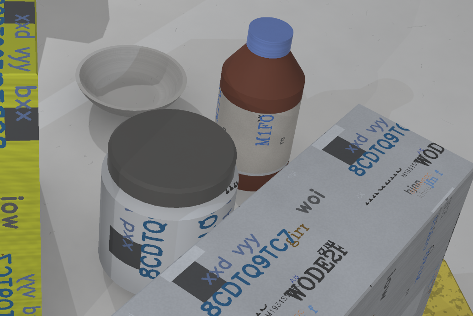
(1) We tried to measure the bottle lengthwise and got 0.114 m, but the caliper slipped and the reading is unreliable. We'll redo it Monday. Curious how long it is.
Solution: close to 0.127 m
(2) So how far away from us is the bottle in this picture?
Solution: Looks like 0.618 m.
